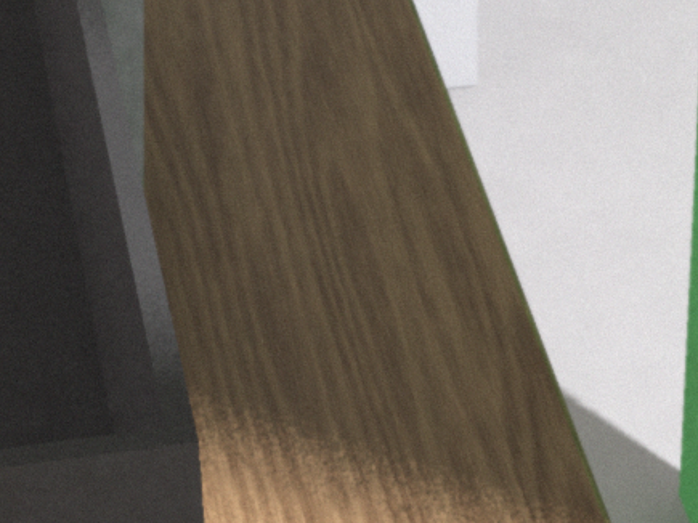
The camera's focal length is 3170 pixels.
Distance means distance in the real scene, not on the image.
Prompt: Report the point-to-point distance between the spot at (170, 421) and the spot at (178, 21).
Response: approx. 34.9 cm

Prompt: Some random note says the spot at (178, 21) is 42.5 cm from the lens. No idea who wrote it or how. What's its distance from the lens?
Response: approx. 87.9 cm

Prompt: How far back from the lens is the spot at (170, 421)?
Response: approx. 54.3 cm

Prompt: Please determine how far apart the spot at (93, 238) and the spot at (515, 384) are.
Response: approx. 10.7 cm

